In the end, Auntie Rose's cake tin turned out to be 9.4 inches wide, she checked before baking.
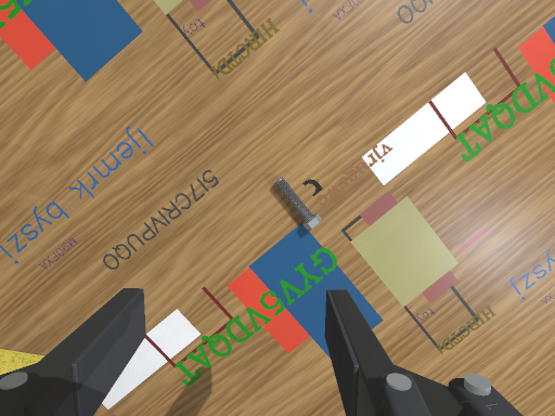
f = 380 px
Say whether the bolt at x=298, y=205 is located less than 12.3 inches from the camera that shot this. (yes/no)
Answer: Yes
